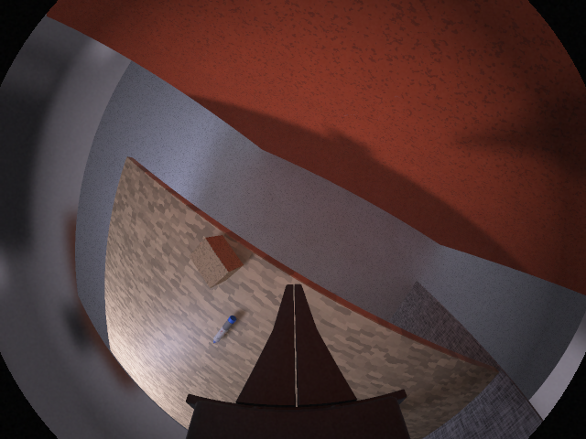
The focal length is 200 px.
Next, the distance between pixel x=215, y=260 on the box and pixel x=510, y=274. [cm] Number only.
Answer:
197.7
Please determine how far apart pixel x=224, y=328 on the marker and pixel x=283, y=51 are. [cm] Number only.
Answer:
51.2
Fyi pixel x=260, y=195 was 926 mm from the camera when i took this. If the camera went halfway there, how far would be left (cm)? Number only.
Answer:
46.3
